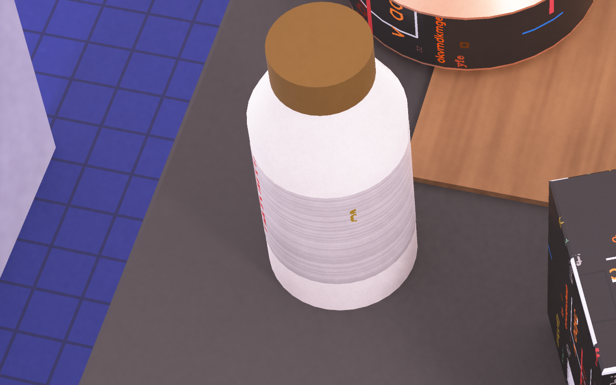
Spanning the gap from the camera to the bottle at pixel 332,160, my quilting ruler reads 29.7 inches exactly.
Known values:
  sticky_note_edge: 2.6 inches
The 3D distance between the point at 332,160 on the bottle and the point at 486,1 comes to 4.7 inches.
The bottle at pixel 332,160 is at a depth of 29.7 inches.
